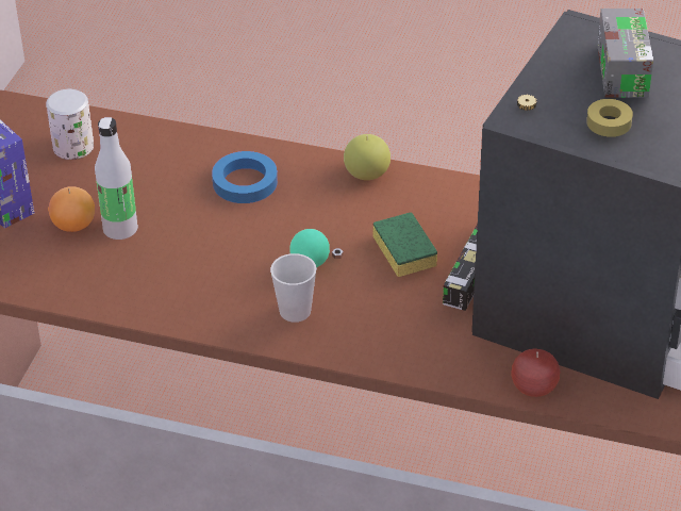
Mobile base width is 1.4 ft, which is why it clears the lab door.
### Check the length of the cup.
roughly 0.4 ft

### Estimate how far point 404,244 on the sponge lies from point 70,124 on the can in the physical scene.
roughly 2.1 ft

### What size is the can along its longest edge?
roughly 0.4 ft

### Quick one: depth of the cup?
roughly 9.5 ft

